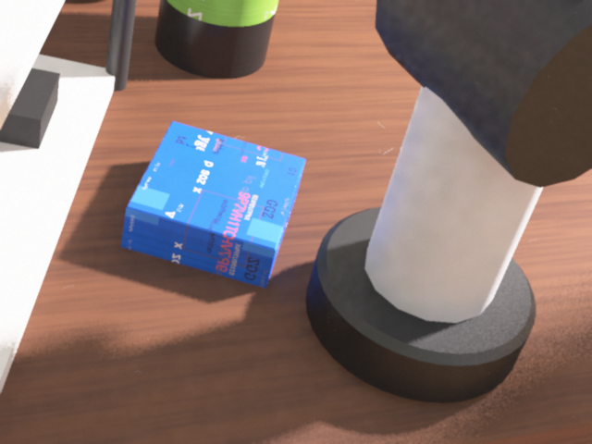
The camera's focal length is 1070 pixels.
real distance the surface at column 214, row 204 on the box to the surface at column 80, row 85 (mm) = 143
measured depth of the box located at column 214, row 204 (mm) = 554
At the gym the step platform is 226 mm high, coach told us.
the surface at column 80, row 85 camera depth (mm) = 641
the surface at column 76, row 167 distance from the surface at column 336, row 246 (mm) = 153
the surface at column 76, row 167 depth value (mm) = 582
